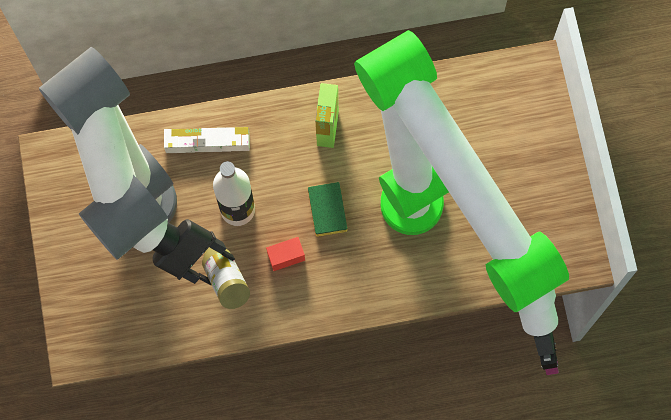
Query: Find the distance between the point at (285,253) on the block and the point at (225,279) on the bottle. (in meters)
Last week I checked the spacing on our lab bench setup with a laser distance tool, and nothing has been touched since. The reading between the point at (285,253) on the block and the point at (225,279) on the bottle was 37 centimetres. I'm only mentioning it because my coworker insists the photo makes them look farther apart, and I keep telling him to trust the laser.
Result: 0.37 m
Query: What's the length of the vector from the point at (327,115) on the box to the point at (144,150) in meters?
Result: It comes to 0.36 m.
